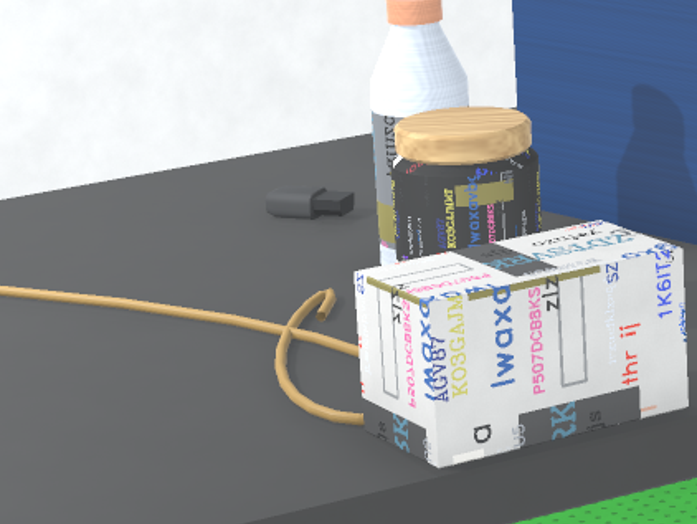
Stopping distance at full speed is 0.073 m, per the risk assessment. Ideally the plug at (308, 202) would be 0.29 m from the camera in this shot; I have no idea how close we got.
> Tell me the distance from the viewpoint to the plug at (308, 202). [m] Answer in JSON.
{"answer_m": 1.81}
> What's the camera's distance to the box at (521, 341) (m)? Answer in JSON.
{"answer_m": 1.38}
